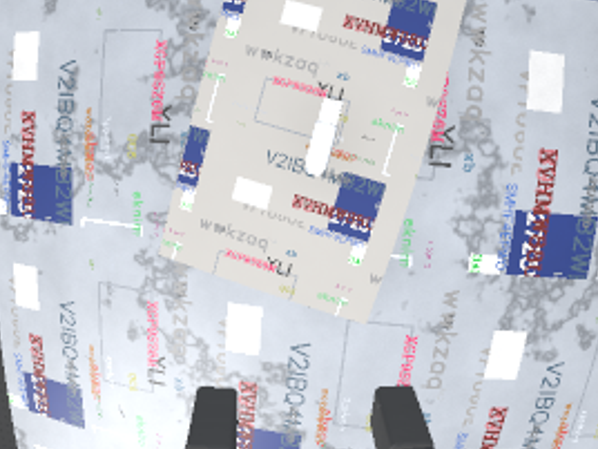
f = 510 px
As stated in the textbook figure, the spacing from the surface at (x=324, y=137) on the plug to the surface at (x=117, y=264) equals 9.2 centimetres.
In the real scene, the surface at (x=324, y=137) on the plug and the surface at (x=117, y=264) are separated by 9.2 centimetres, point to point.
